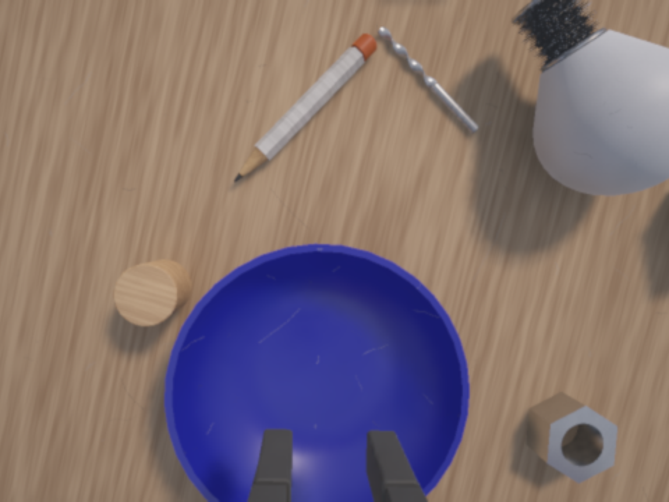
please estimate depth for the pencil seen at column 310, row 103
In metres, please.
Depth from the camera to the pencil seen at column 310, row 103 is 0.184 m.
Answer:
0.184
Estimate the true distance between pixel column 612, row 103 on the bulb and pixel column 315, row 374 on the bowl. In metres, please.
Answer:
0.161
